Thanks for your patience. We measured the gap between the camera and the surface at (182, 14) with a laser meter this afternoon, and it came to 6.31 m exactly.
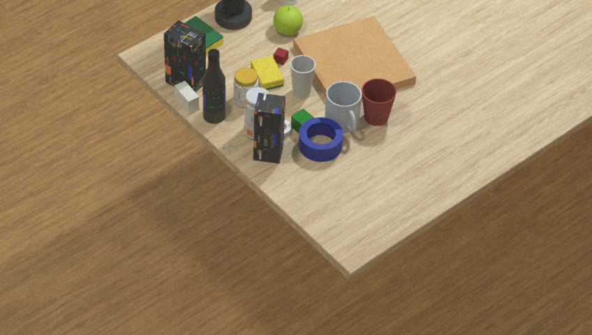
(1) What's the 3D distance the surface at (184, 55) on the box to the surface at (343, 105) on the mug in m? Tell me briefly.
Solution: 0.5 m
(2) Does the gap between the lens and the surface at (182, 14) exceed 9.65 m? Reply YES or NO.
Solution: NO
